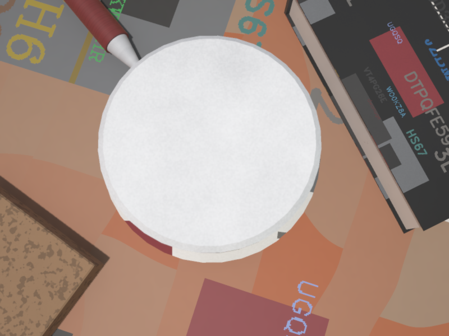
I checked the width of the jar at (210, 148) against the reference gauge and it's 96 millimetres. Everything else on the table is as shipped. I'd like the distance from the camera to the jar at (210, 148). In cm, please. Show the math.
Real size ≈ 9.6 cm (as stated)
Opposite edges: (98, 149), (321, 149)
Size in the image = 321 - 98 = 223 px
Focal length ≈ 510 px
Depth = focal length × real size / size in the image = 510 × 9.6 / 223 = 22.0 cm
